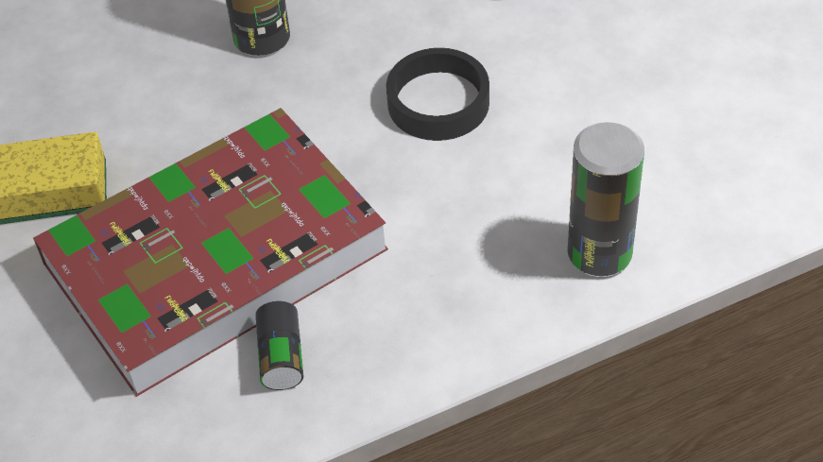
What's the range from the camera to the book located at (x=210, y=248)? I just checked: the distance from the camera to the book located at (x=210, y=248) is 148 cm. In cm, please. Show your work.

Depth ≈ 148.0 cm, as given
There's nothing to calculate: the depth is 148.0 cm.
